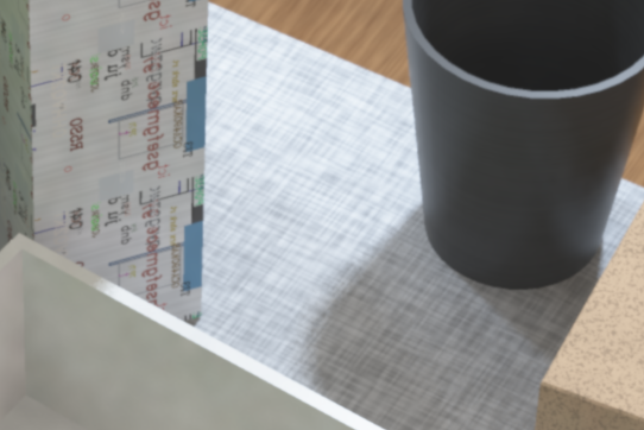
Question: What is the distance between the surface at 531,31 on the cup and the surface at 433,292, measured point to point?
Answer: 0.1 m

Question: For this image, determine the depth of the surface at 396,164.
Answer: 1.42 m

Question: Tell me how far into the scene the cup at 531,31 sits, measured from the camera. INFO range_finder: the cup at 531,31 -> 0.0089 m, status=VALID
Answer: That 0.0089 m doesn't fit this picture. I'd estimate 1.38 m.

